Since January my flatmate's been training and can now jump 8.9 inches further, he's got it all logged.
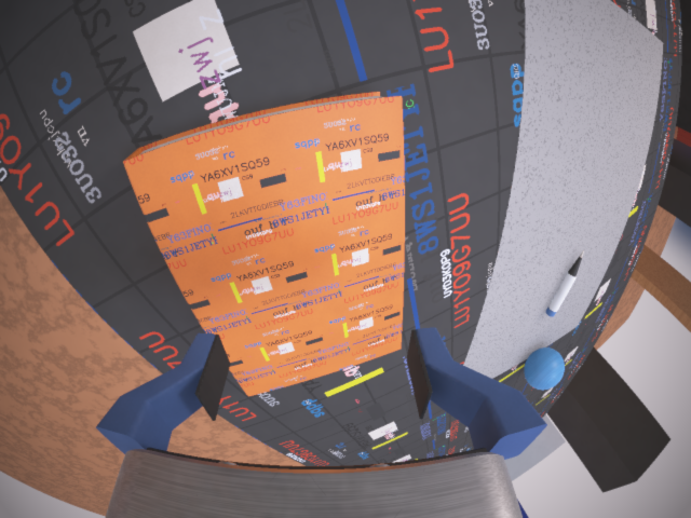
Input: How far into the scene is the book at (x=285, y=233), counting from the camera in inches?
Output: 5.4
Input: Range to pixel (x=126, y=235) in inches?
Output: 5.2
